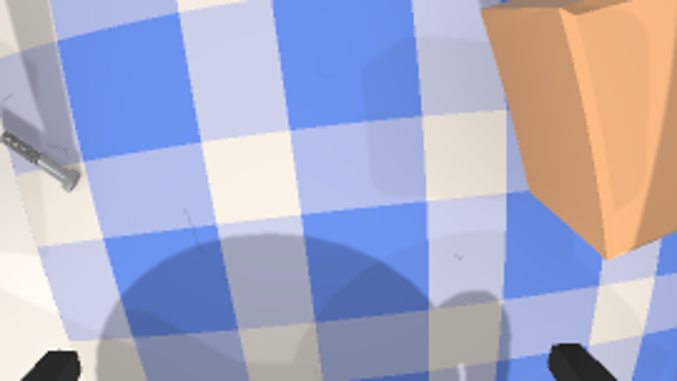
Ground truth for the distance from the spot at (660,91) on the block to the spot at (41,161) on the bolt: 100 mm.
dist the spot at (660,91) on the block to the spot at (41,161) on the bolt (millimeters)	100
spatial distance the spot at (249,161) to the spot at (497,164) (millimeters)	45
